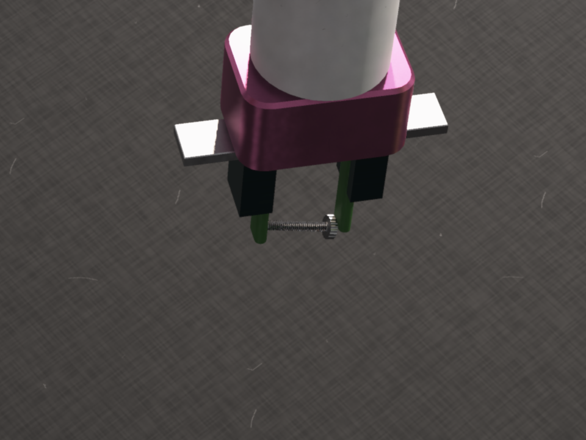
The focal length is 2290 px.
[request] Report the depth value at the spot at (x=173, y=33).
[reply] Approx. 162 cm
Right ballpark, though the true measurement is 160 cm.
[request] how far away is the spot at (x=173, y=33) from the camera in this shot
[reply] 160 cm
